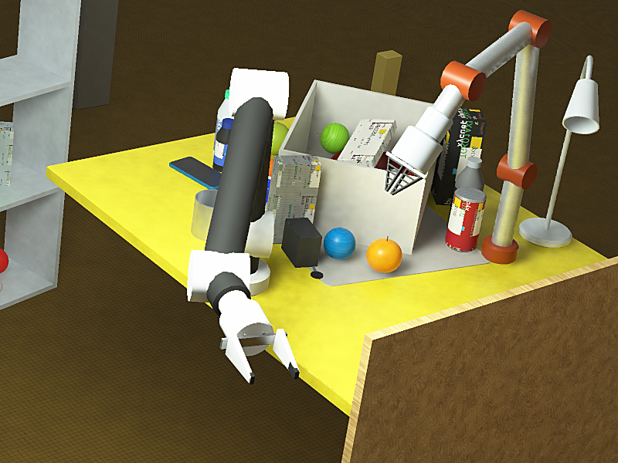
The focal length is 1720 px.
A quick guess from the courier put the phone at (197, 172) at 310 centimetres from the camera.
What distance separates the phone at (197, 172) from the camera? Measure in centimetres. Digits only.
367
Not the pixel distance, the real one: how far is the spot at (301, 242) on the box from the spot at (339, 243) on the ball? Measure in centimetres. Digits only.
8
